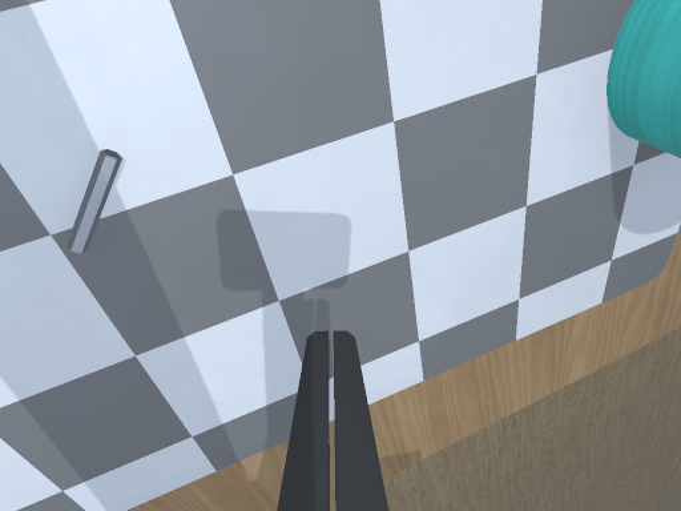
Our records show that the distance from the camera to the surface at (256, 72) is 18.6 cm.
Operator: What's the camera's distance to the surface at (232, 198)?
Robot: It's 21.2 cm away.
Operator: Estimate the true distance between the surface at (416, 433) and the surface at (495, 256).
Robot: 17.4 cm
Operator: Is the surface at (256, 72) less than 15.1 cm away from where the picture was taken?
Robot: No
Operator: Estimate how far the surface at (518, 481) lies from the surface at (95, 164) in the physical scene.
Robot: Straight line: 337.2 cm.
